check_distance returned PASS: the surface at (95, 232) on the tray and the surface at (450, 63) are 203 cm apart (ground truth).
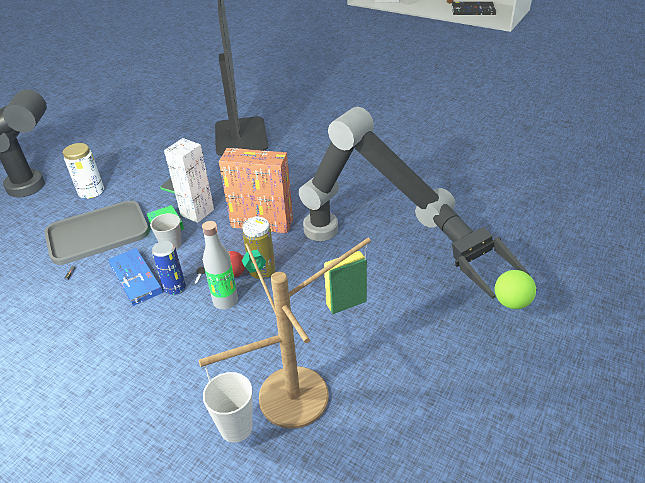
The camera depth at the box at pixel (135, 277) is 189 cm.
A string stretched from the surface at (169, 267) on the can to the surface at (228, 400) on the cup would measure 53 cm.
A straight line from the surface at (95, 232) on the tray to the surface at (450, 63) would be 203 cm long.
